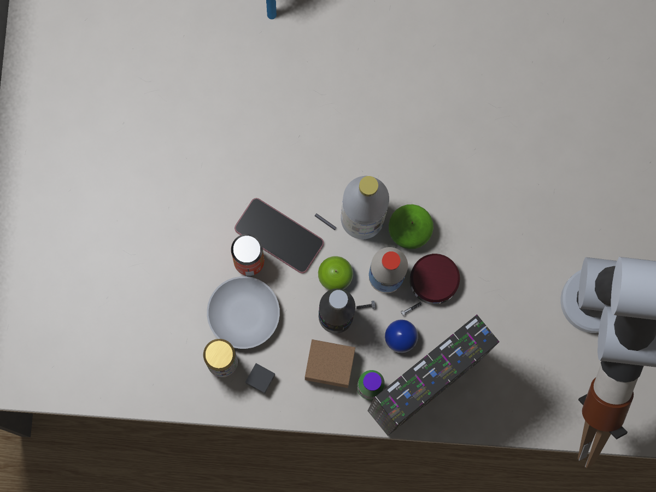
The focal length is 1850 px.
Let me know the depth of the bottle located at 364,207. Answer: 300 cm.
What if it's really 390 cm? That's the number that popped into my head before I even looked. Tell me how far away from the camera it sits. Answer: 300 cm.
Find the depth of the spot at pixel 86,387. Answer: 317 cm.
